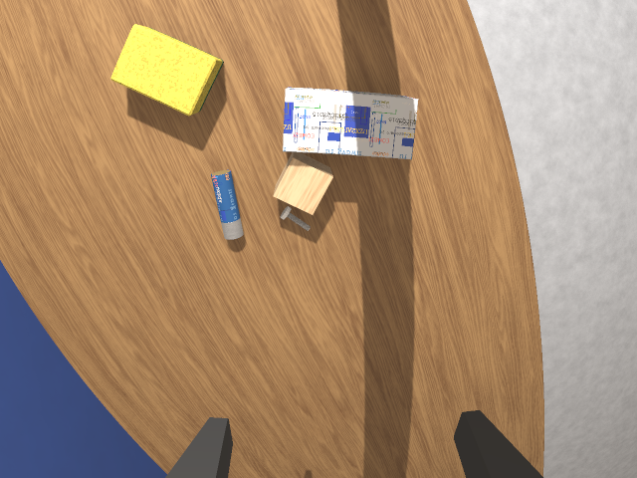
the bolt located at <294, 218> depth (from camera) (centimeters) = 43.2
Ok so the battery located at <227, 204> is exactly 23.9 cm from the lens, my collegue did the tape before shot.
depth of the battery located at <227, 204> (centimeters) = 23.9
